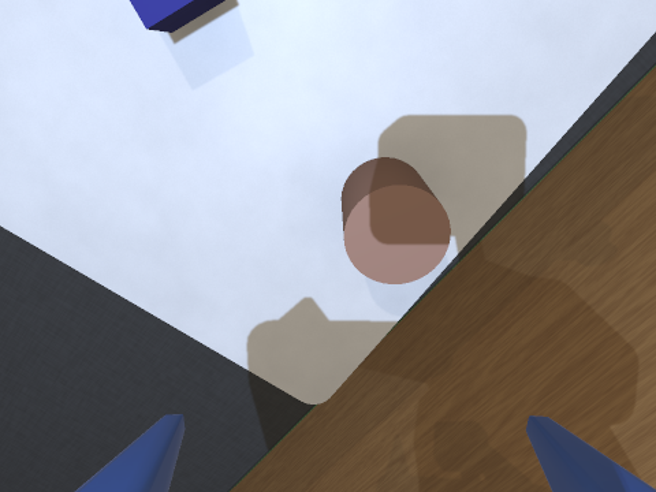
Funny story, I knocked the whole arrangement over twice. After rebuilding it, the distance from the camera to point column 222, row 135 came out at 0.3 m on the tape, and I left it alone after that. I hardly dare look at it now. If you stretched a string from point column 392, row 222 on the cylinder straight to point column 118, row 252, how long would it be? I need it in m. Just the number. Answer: 0.198
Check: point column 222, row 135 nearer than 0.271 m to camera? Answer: No
